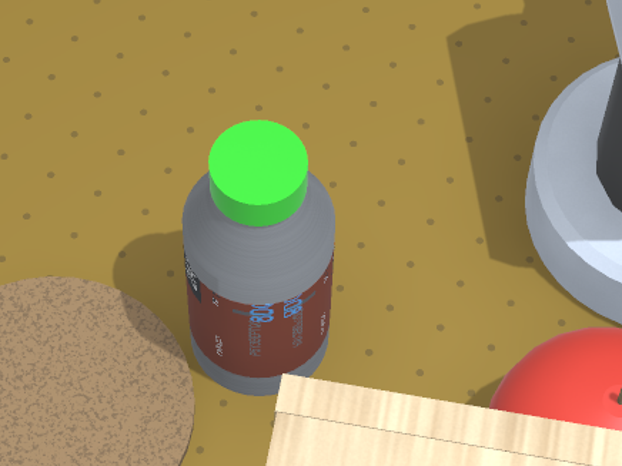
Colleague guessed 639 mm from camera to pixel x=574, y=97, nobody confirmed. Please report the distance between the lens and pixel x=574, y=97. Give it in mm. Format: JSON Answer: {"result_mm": 720}
